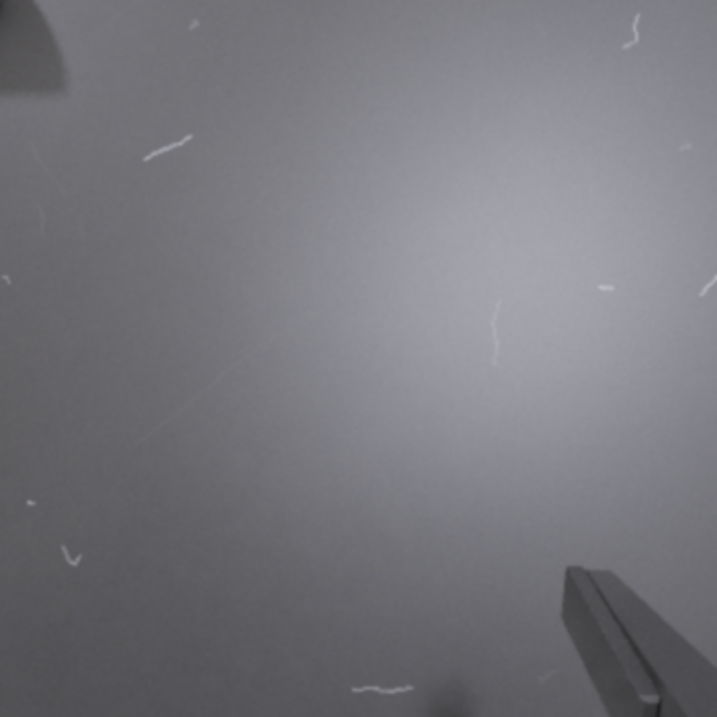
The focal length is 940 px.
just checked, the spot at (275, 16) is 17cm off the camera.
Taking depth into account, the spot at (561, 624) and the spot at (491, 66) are 9.5cm apart.
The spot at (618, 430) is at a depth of 15.4cm.
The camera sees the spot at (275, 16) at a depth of 17cm.
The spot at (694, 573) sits 14.9cm from the camera.
